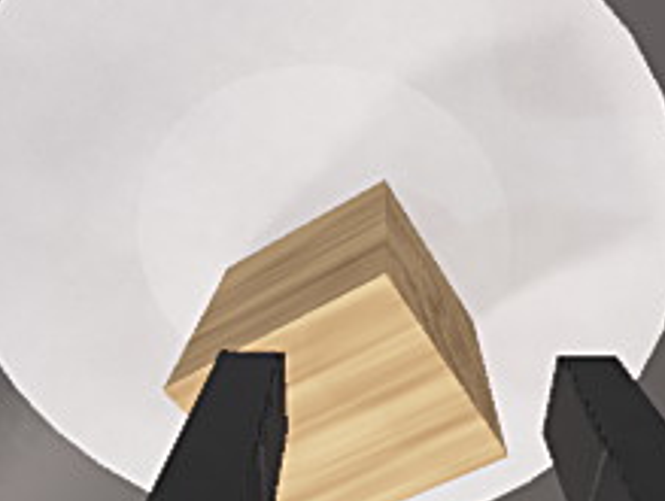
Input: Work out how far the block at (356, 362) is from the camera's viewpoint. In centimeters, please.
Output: 13.1 cm
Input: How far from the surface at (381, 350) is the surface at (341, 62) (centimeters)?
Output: 8.2 cm
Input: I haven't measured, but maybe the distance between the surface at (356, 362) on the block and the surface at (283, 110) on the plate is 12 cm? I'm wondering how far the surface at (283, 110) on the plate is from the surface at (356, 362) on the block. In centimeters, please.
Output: 7.9 cm
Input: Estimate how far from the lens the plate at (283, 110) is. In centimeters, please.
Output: 16.8 cm
